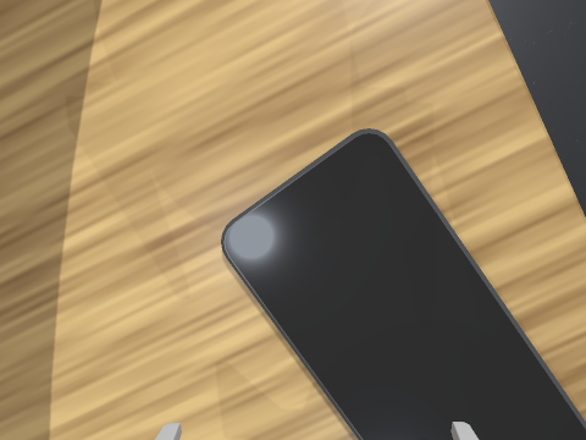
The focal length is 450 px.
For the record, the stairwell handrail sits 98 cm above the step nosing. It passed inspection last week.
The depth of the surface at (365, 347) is 17.3 cm.
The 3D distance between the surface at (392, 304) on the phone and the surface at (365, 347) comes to 2 cm.
